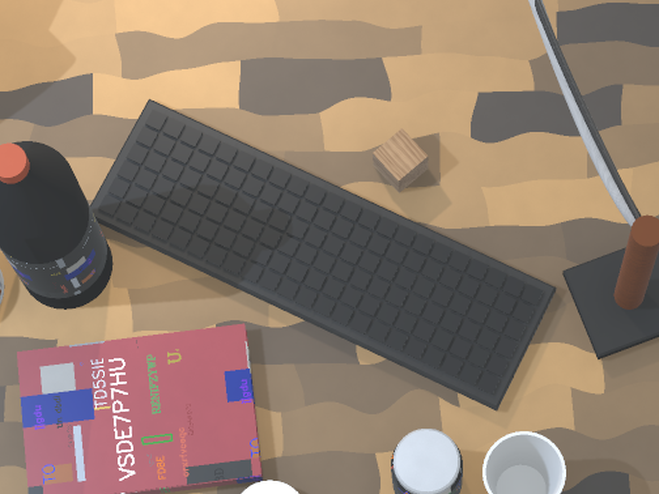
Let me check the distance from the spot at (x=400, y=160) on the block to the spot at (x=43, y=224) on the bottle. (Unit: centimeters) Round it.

38cm

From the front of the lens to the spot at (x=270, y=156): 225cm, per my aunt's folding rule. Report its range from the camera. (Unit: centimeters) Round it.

225cm

